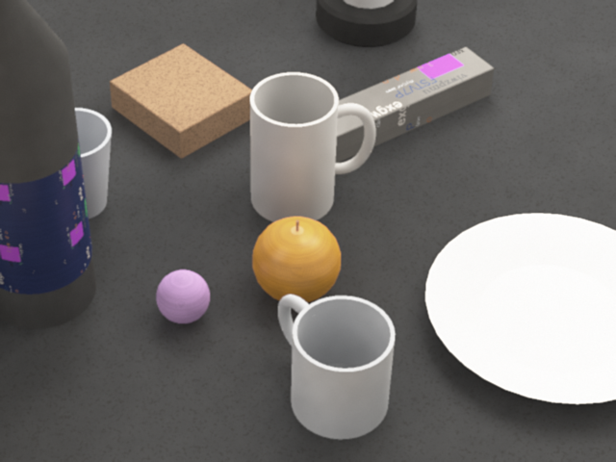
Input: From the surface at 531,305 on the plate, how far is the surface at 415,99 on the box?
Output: 9.9 inches.
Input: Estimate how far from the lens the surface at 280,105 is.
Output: 46 inches.
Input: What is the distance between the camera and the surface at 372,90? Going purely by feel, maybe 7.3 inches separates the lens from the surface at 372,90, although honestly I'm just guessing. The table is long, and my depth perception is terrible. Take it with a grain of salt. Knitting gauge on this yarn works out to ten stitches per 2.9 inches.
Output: 49.6 inches.
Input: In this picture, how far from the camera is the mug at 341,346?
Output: 40.9 inches.
